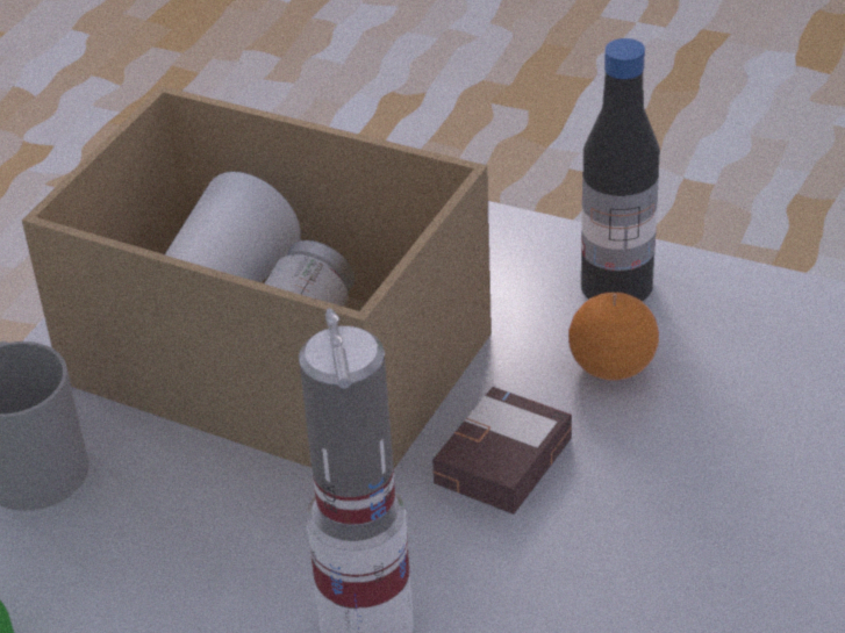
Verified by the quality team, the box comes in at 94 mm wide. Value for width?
94 mm
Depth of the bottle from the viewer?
about 1845 mm
